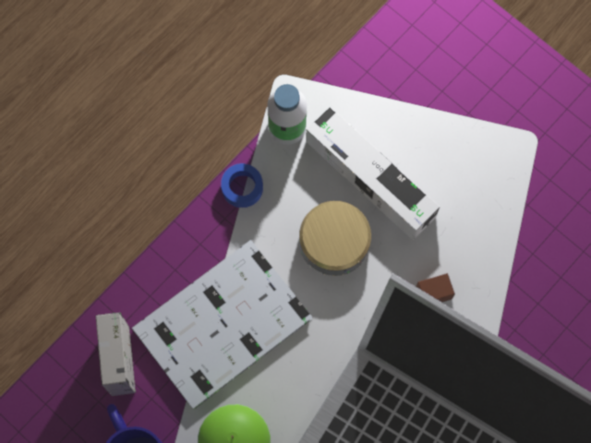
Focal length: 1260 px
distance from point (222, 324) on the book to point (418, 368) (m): 0.24
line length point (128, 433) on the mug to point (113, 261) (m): 1.04
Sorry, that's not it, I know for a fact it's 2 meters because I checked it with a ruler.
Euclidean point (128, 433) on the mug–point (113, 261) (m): 2
